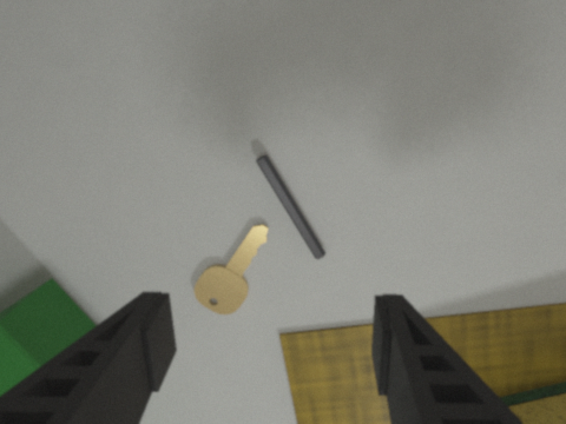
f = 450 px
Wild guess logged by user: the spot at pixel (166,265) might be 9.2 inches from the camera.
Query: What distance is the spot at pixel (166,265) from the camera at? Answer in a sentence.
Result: Along the camera's viewing axis, the spot at pixel (166,265) is 8.3 inches out.
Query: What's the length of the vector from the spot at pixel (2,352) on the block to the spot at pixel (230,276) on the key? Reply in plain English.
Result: Straight-line distance, the spot at pixel (2,352) on the block to the spot at pixel (230,276) on the key: 3.7 inches.
